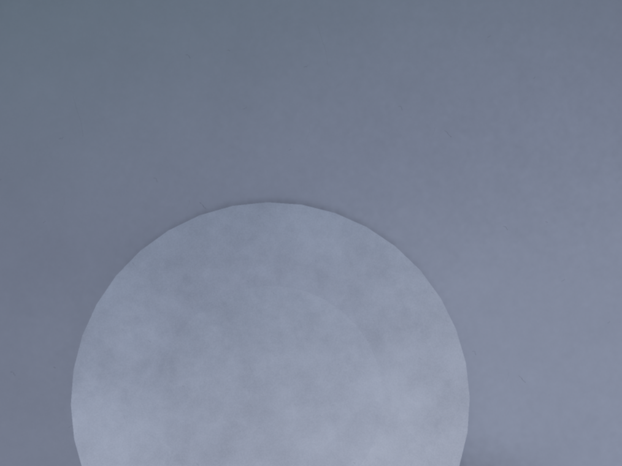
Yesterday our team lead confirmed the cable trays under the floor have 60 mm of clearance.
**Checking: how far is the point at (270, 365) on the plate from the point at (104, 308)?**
approx. 102 mm

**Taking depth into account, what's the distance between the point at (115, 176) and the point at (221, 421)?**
approx. 159 mm

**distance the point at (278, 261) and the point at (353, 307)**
approx. 52 mm

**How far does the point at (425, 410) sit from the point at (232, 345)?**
approx. 119 mm

